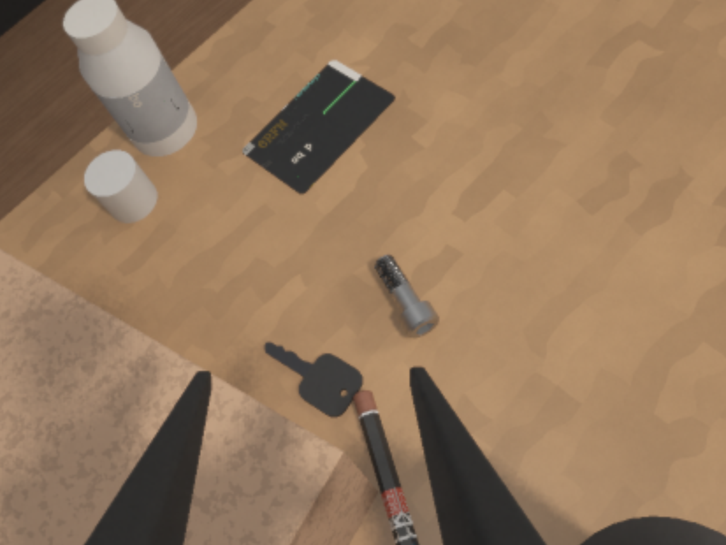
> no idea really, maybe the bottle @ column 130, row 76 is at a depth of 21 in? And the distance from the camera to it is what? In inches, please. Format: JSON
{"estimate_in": 15.6}
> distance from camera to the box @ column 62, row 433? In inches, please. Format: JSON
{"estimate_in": 11.4}
